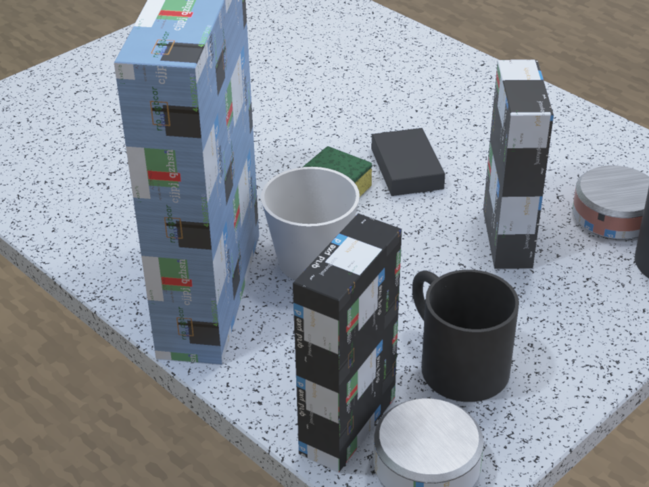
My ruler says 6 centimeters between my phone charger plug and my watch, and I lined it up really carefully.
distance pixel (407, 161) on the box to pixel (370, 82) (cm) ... 19
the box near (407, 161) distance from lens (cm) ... 121
